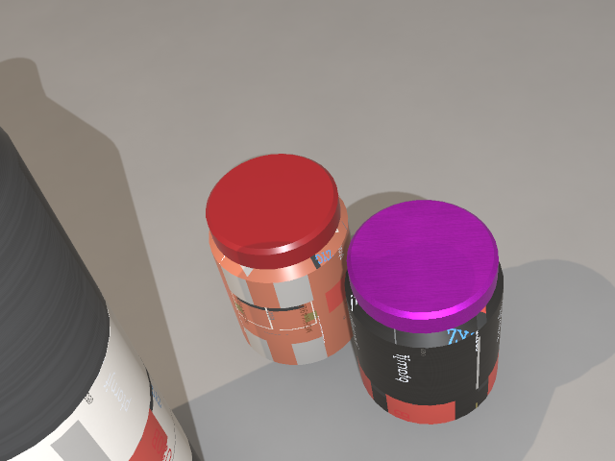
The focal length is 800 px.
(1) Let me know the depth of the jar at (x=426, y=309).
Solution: The range from the camera to the jar at (x=426, y=309) is 13.1in.
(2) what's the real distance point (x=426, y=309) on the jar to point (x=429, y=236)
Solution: In the real scene, point (x=426, y=309) on the jar and point (x=429, y=236) are separated by 1.5in, point to point.
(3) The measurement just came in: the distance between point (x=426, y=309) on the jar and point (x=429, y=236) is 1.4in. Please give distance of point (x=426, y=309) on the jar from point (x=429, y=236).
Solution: Straight-line distance, point (x=426, y=309) on the jar to point (x=429, y=236): 1.4in.
